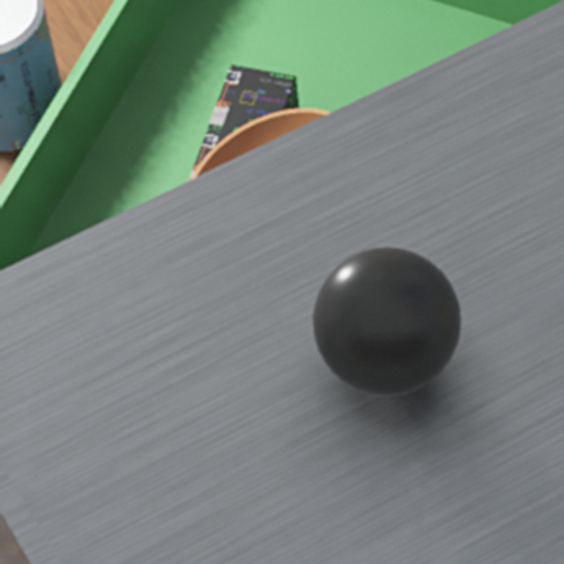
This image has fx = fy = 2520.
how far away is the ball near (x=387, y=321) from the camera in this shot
93.3 cm

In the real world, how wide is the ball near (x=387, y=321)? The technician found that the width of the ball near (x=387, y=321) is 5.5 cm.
5.5 cm

